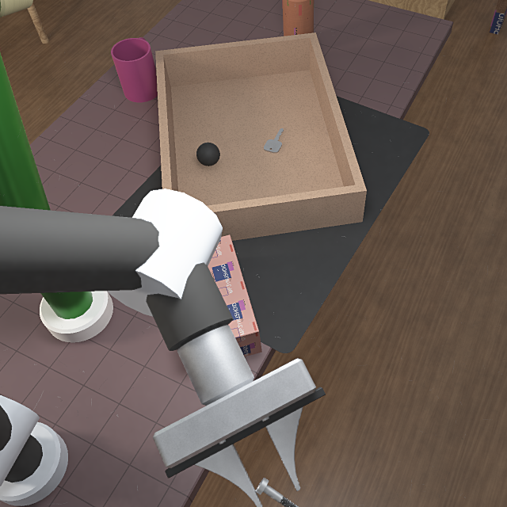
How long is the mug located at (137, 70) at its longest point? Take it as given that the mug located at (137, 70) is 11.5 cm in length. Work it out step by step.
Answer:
True size = 11.5 cm (from the question)
There's nothing to calculate: the length is 11.5 cm.
